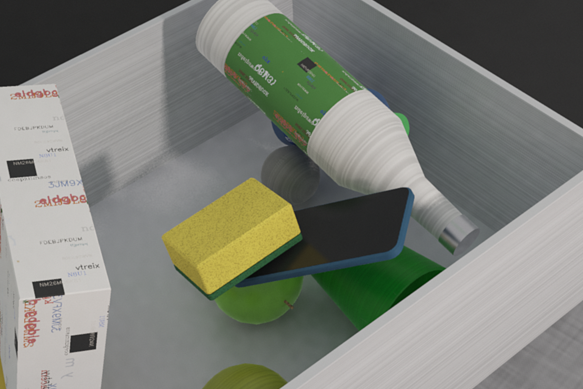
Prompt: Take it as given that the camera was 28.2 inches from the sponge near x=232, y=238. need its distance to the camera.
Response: Relative to the camera, the sponge near x=232, y=238 sits at a depth of 28.2 inches.

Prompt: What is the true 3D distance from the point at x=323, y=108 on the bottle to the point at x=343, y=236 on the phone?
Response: The straight-line distance between the point at x=323, y=108 on the bottle and the point at x=343, y=236 on the phone is 3.7 inches.

